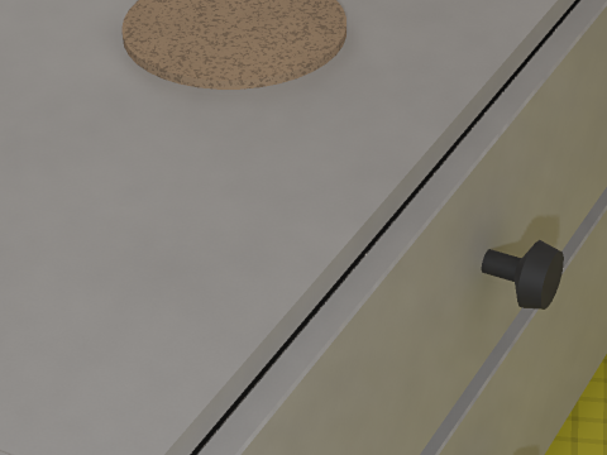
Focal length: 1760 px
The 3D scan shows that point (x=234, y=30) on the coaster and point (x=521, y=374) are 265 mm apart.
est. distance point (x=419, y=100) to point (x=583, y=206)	214 mm.
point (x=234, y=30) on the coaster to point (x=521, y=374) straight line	265 mm.
